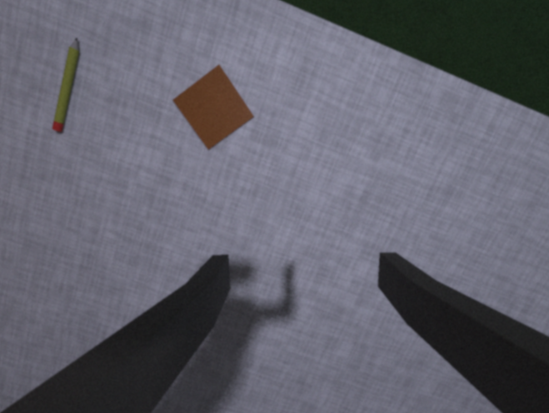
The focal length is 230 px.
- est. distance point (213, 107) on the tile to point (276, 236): 217 millimetres
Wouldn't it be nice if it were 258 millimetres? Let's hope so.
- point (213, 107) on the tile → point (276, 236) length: 217 millimetres
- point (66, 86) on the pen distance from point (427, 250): 598 millimetres
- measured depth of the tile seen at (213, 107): 333 millimetres
